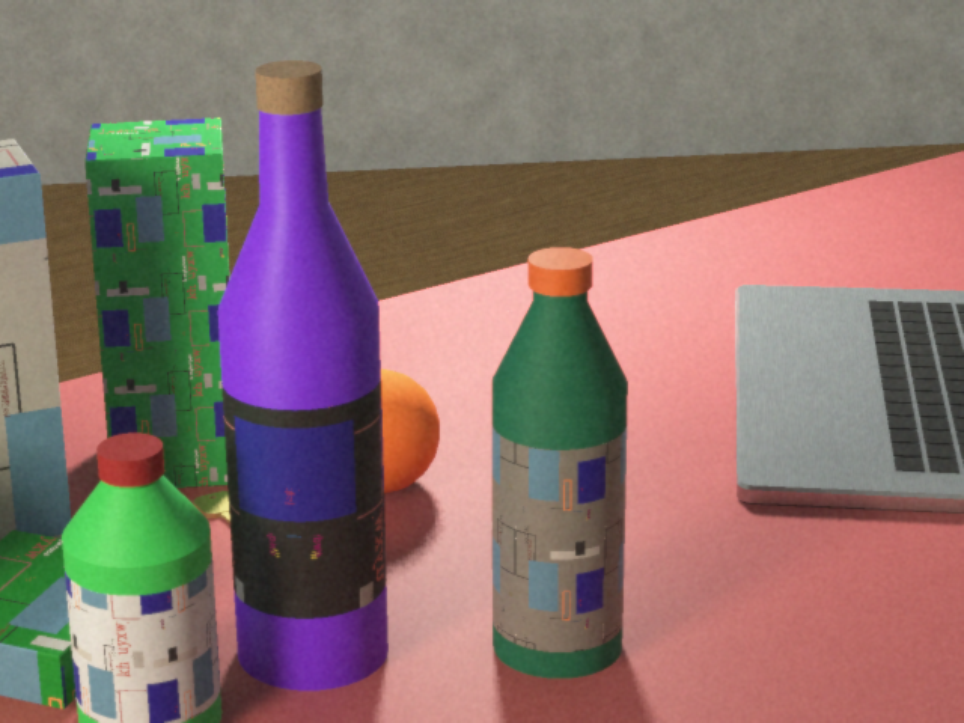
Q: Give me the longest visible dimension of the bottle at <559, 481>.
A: 21 centimeters
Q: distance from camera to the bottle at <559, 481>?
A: 102 centimeters
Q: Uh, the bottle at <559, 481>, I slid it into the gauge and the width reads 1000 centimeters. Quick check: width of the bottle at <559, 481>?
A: It looks closer to 6 centimeters, so I'd double-check that 1000 centimeters.
